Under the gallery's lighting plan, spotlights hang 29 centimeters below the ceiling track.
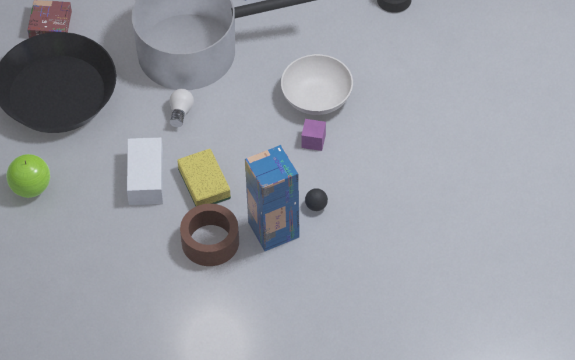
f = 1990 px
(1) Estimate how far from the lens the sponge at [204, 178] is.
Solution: 372 centimeters
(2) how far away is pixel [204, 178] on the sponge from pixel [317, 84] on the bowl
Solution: 32 centimeters
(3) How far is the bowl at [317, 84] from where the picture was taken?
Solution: 388 centimeters
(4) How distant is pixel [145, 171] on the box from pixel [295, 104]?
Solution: 32 centimeters
